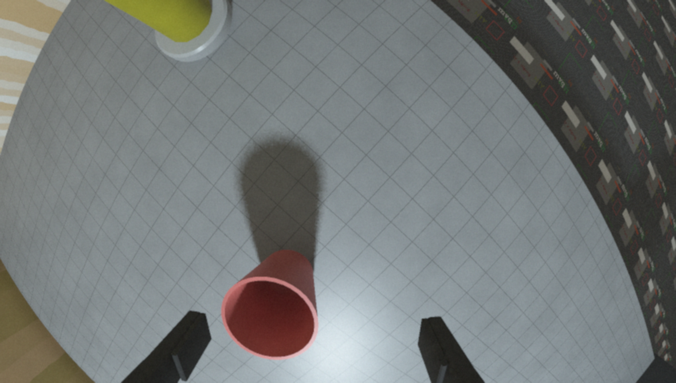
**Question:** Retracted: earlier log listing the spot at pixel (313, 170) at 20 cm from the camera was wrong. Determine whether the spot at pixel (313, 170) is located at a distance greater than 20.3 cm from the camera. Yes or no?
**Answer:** Yes

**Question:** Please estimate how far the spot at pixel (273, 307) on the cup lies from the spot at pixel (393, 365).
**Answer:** 17.2 cm

